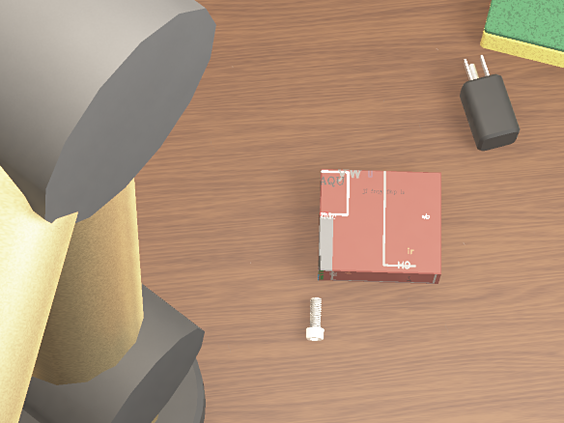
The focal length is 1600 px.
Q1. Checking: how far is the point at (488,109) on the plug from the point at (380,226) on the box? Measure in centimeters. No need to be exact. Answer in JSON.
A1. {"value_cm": 12}

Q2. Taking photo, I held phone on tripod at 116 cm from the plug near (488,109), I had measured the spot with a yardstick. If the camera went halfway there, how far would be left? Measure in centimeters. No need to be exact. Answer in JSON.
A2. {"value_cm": 58}

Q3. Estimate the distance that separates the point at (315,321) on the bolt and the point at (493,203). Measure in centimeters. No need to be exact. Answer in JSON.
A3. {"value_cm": 16}

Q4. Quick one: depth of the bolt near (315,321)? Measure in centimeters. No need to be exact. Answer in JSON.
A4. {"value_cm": 113}

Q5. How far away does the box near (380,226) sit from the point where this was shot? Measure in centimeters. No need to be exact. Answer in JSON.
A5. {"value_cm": 113}

